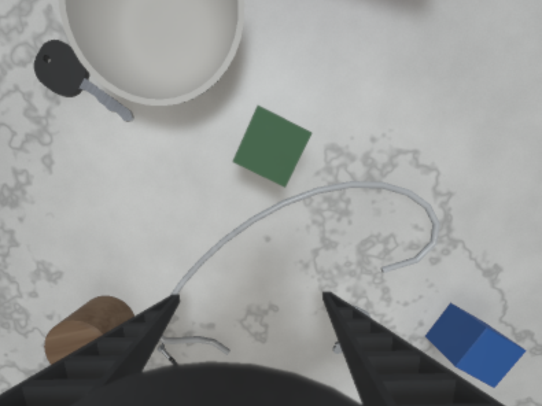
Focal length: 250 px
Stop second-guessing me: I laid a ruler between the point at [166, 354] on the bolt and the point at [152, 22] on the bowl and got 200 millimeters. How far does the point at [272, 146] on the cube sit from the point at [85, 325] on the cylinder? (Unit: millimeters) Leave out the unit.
138
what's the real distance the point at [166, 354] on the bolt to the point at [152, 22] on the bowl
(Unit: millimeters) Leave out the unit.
200
